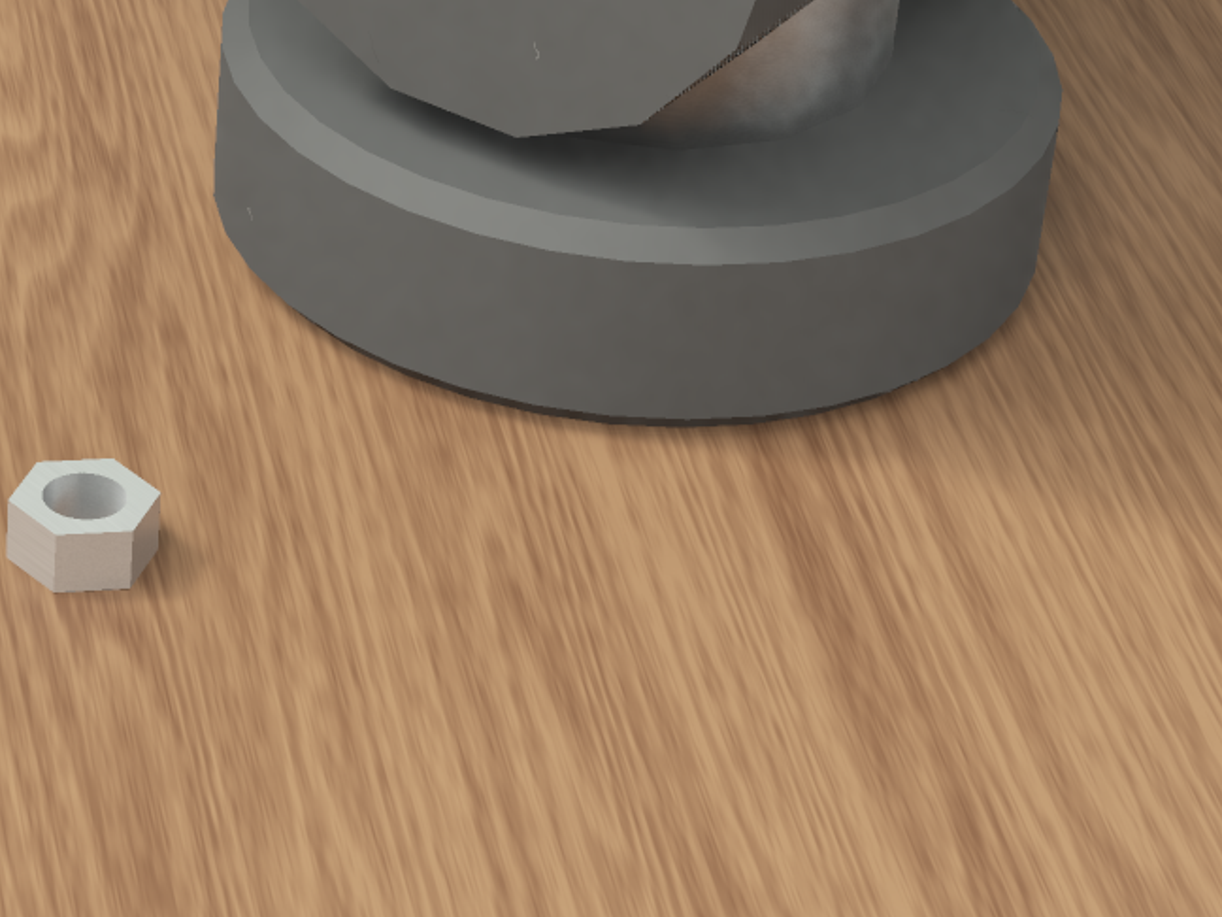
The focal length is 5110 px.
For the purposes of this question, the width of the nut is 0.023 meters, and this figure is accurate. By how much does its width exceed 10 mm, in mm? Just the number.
13
